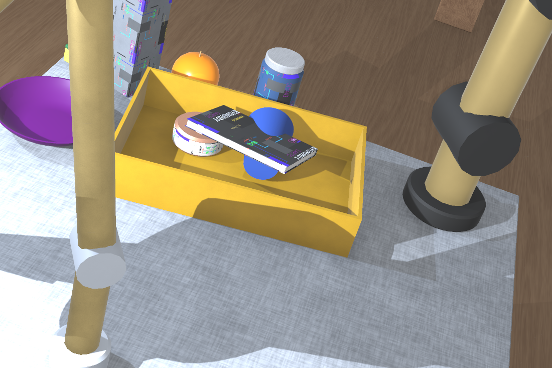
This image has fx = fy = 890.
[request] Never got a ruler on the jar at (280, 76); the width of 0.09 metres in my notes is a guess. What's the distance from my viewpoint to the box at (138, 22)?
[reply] It's about 1.44 metres away.
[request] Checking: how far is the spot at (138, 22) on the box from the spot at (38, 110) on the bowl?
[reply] About 0.21 metres, straight-line.
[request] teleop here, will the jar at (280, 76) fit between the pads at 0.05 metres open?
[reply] No
